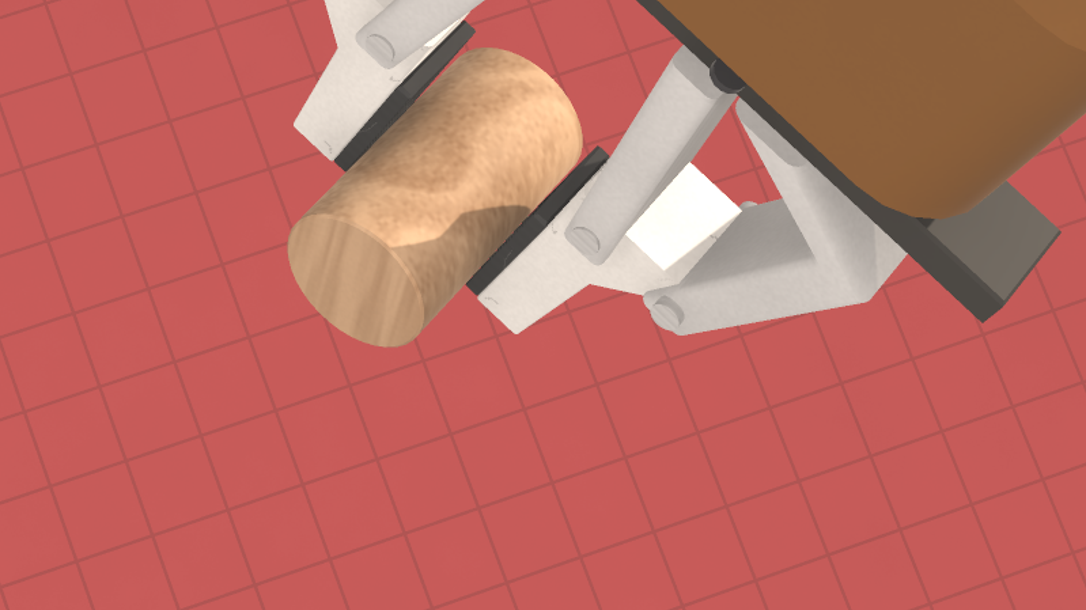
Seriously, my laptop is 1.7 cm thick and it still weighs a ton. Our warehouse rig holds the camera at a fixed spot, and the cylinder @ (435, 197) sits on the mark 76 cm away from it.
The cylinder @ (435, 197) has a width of 3.2 cm.
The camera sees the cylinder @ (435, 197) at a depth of 76 cm.
